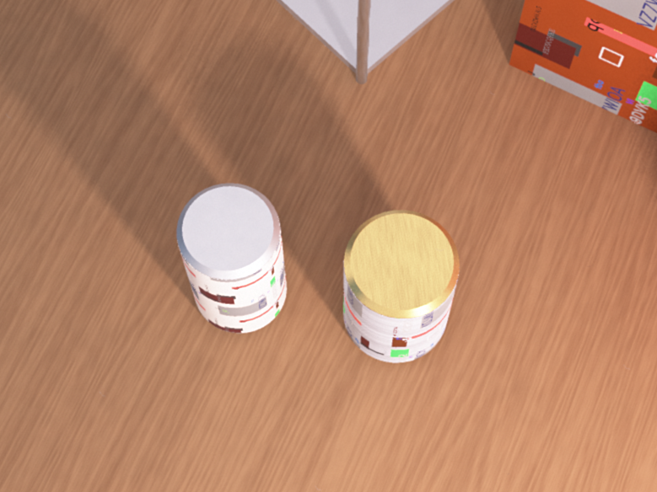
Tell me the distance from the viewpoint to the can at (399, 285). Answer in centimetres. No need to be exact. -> approximately 84 cm
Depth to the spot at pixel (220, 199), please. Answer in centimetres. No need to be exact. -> approximately 85 cm
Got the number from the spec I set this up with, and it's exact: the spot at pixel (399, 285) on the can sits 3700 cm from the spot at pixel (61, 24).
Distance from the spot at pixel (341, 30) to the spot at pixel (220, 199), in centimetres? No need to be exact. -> approximately 23 cm
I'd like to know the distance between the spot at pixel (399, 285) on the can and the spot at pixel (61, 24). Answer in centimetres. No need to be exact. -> Roughly 38 cm. The 3700 cm figure must have the wrong number or unit.
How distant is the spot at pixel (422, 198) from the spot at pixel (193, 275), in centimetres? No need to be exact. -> approximately 21 cm
